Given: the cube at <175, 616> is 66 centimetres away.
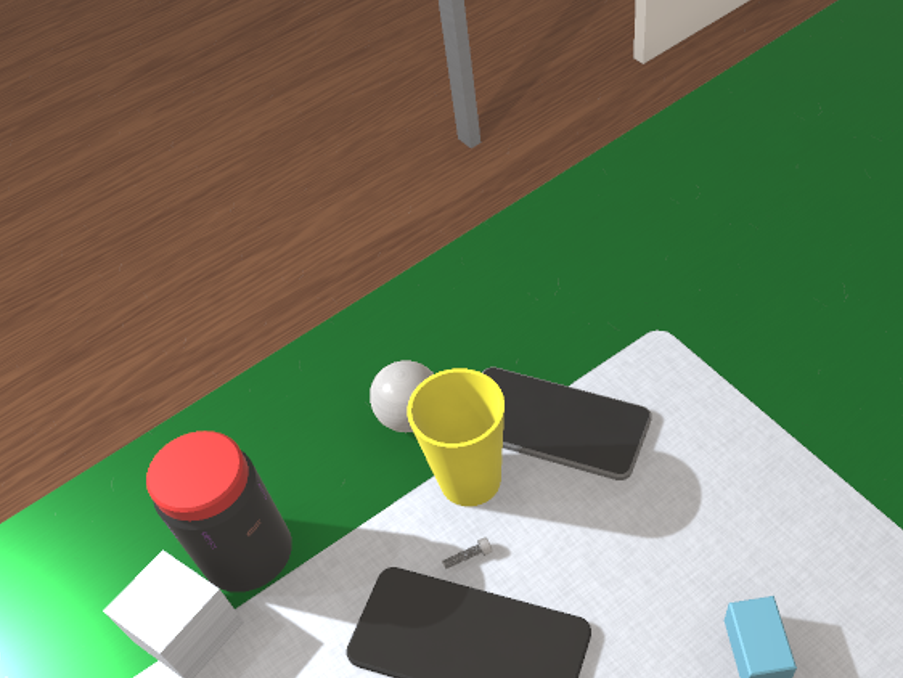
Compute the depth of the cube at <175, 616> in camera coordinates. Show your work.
Depth = 66.0 cm (given)
There's nothing to calculate: the depth is 66.0 cm.
